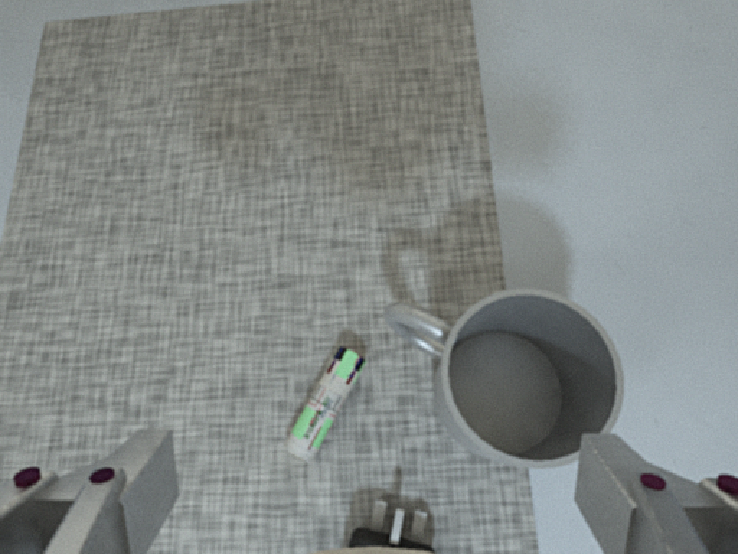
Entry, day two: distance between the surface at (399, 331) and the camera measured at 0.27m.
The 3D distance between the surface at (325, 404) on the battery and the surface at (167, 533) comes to 0.113m.
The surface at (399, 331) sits 0.27m from the camera.
